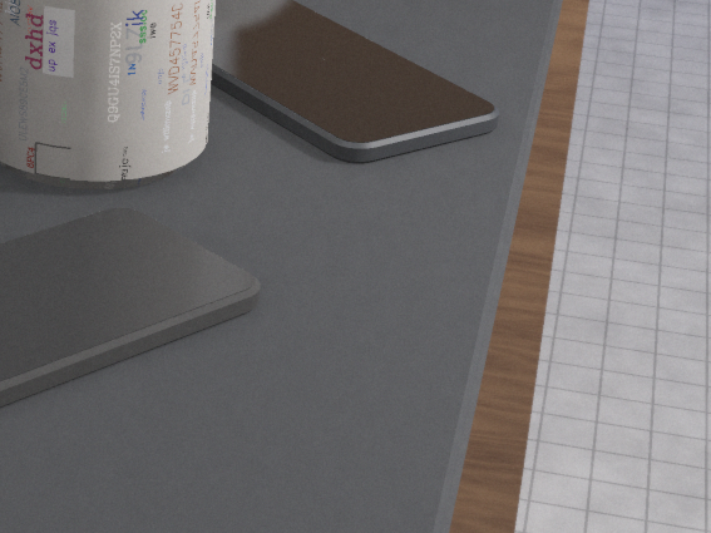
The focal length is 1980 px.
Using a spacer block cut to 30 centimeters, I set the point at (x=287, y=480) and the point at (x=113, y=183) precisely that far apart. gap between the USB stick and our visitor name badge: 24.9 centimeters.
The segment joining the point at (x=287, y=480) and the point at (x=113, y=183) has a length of 30 centimeters.
